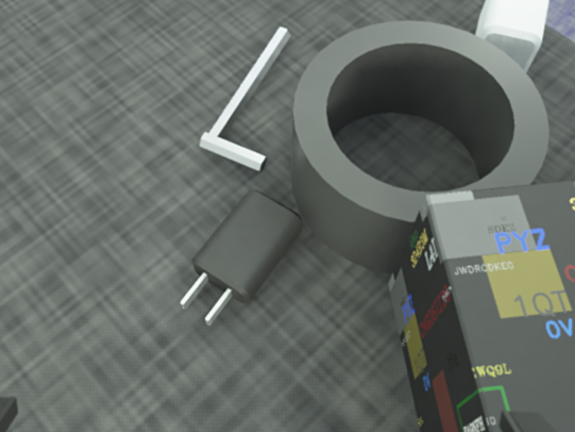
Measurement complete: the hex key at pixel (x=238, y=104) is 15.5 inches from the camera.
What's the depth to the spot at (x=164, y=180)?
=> 14.8 inches
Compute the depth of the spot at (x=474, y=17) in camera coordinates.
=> 17.6 inches
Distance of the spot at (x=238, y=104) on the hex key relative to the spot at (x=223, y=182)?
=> 2.2 inches
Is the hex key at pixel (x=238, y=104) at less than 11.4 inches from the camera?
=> no
